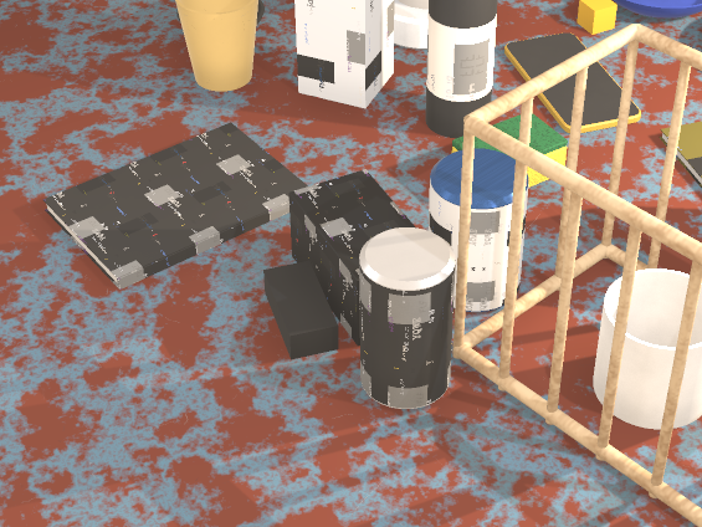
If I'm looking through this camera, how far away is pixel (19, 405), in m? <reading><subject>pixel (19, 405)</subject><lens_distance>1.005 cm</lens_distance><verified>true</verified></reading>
About 1.005 metres, going by the photo. Is 1.005 cm a typo?

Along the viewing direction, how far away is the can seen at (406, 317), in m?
Its depth is about 0.935 metres.

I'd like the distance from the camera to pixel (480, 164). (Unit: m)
Depth: 1.04 metres.

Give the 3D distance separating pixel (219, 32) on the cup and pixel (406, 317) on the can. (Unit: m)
Approximately 0.449 metres.

